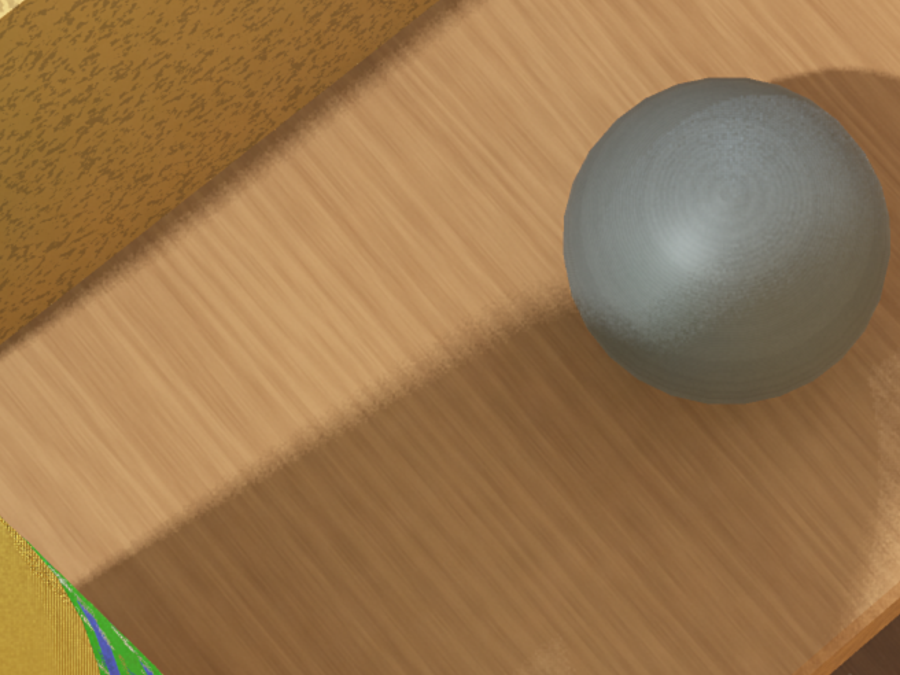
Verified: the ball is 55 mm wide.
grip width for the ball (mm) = 55
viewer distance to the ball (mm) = 540
